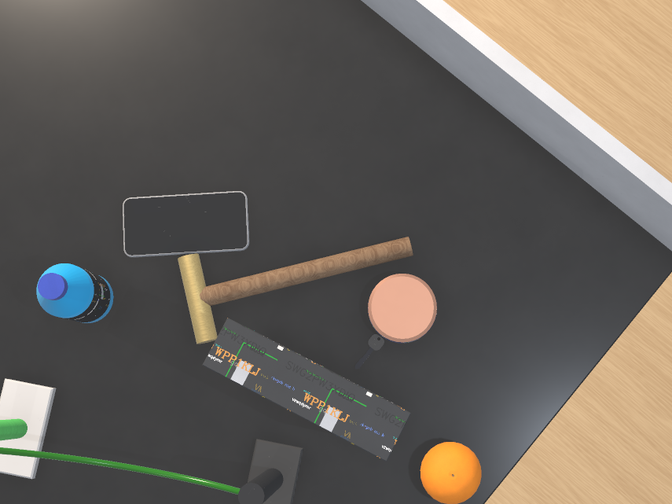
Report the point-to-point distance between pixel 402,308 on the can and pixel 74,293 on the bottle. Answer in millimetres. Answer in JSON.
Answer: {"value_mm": 388}
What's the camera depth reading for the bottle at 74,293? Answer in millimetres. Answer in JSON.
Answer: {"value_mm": 1201}
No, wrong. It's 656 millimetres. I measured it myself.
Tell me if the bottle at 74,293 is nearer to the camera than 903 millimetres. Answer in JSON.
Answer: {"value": true}
